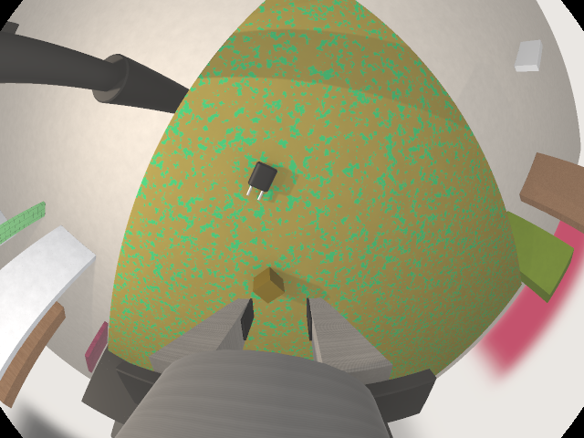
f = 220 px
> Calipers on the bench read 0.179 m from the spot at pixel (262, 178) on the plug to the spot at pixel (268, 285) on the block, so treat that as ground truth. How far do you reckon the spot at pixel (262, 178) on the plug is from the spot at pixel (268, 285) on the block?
I get 0.179 m.
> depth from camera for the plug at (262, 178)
0.312 m from the camera.
